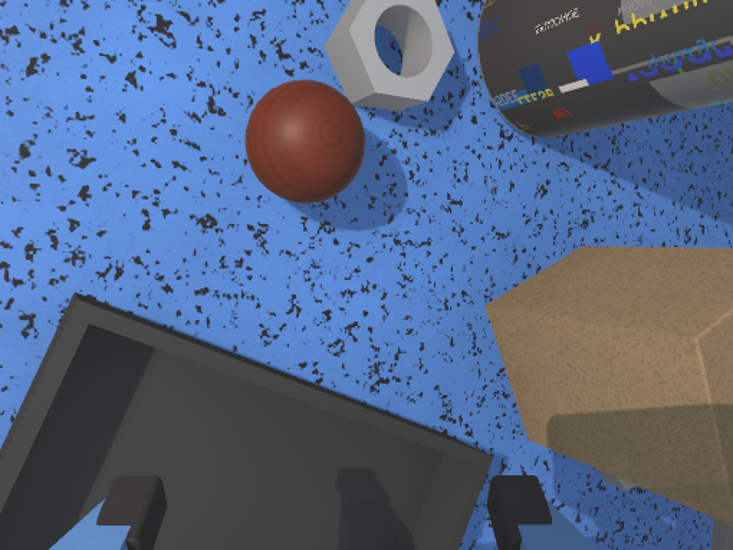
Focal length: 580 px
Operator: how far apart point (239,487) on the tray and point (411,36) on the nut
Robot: 181mm
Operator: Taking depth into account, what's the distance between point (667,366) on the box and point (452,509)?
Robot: 101mm
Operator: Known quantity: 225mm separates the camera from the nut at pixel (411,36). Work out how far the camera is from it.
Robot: 225mm
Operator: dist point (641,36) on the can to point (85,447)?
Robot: 219mm
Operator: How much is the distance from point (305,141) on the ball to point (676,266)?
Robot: 153mm
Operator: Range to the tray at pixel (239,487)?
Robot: 208mm
